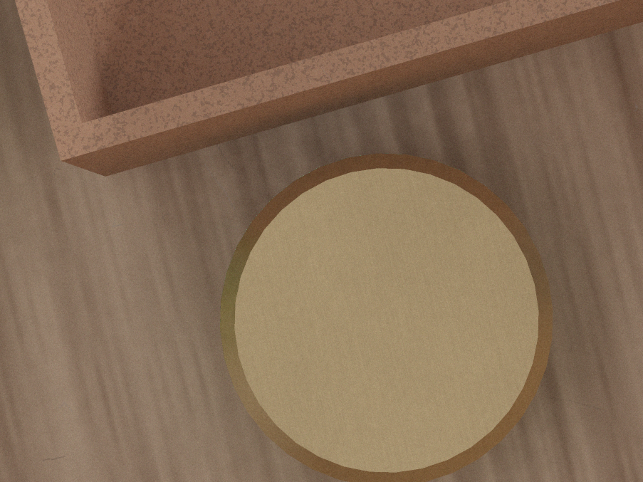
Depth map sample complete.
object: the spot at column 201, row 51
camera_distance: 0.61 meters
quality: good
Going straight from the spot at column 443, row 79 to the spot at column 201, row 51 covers 0.08 meters.
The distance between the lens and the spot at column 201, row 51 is 0.61 meters.
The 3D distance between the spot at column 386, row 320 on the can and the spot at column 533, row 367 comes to 0.05 meters.
